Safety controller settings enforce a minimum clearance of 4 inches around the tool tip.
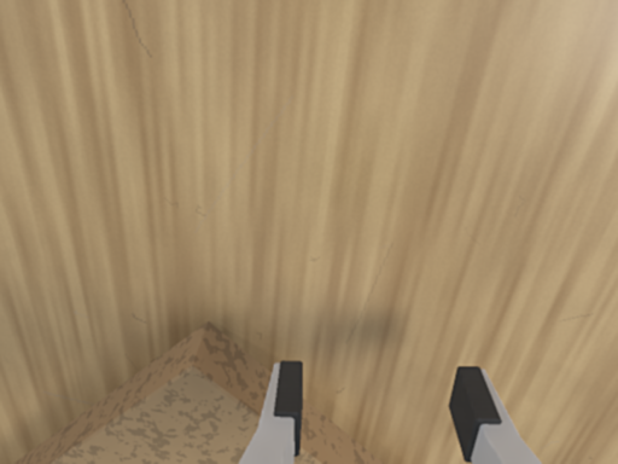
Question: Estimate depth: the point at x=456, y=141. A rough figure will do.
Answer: about 5 inches

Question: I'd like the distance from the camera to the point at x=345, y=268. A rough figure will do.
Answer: about 6 inches

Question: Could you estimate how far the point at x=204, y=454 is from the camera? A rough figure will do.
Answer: about 6 inches

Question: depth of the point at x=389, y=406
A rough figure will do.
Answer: about 7 inches

